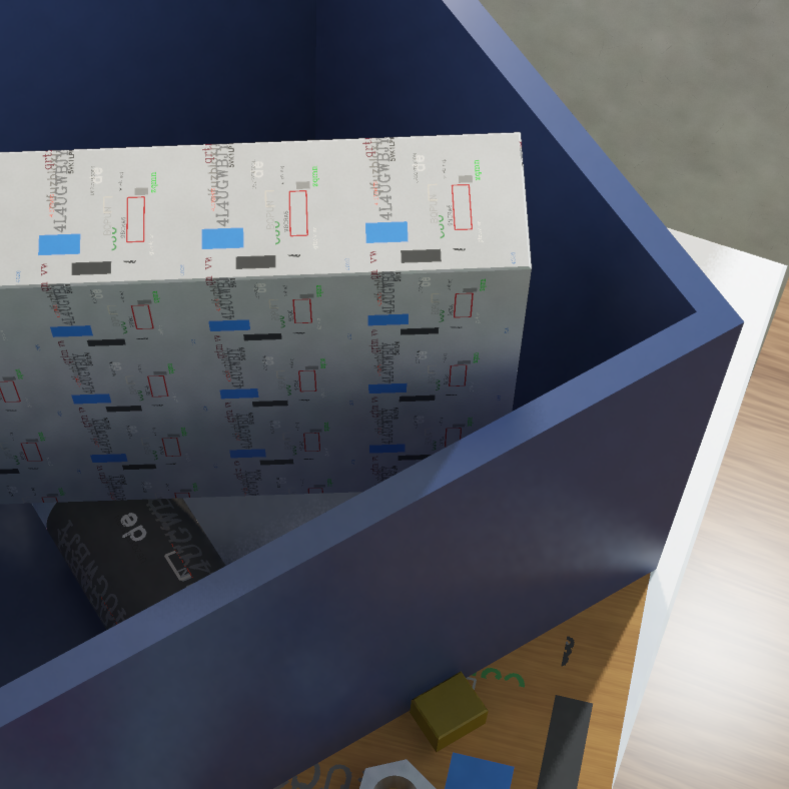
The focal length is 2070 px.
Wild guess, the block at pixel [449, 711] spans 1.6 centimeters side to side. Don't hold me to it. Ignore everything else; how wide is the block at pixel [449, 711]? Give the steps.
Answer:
Distance ≈ 91.2 cm
Edge pixels: (421, 727), (476, 695)
Size in the image = sqrt((476 - 421)^2 + (727 - 695)^2) = 64 px
Actual size = distance * size in the image / focal length = 91.2 * 64 / 2070 = 2.8 cm
